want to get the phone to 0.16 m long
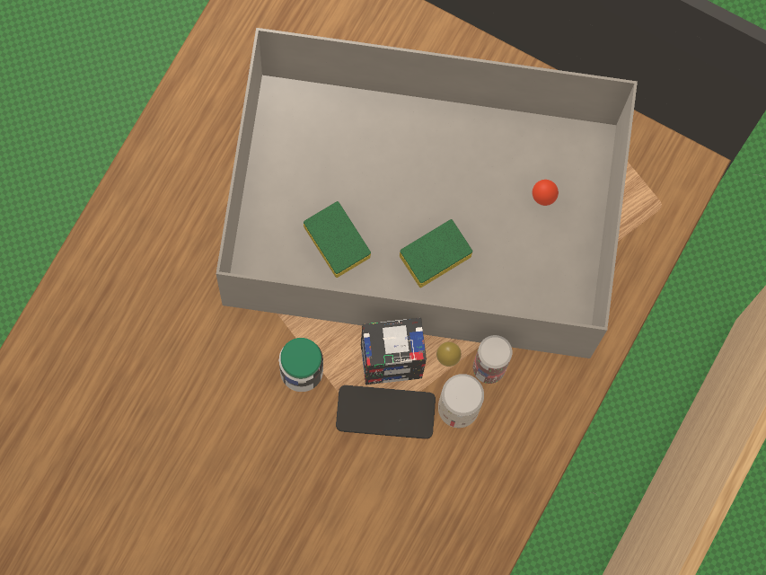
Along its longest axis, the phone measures 0.15 m.
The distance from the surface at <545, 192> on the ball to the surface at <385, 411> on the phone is 0.44 m.
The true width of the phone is 0.07 m.
